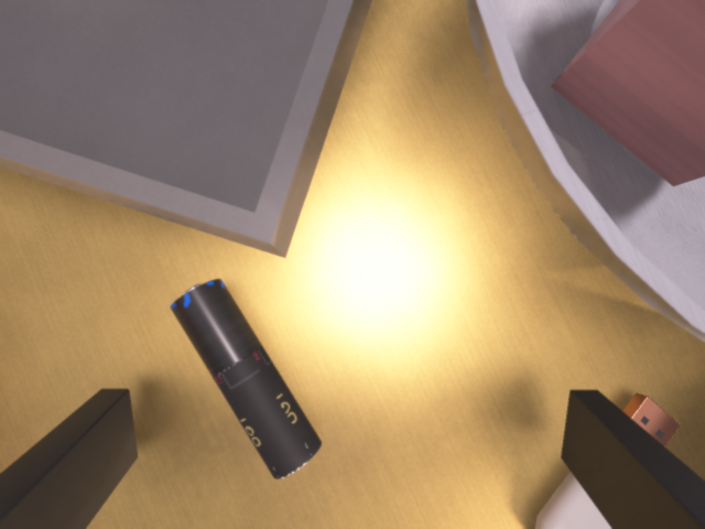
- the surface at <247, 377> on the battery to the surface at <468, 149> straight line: 8.8 cm
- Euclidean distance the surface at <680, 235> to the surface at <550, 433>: 6.5 cm
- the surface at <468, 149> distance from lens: 12.4 cm
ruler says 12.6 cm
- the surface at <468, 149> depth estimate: 12.6 cm
